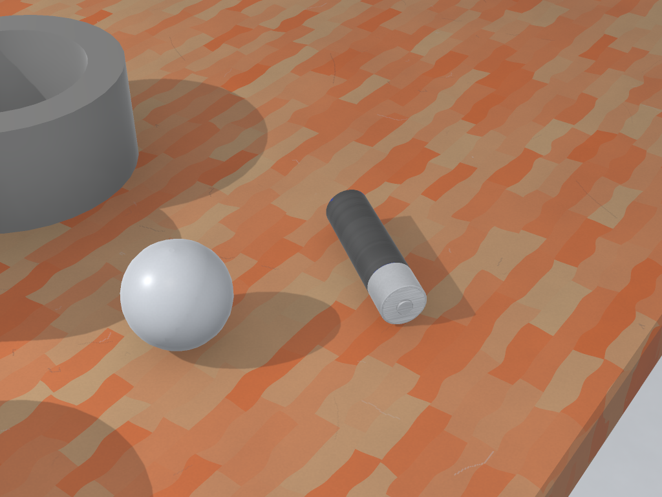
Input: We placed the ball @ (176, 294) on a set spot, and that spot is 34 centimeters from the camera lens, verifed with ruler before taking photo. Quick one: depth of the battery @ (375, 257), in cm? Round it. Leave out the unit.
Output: 38
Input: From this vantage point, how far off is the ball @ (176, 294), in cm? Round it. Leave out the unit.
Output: 34
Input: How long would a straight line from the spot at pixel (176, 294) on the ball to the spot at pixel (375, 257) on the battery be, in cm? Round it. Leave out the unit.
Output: 8
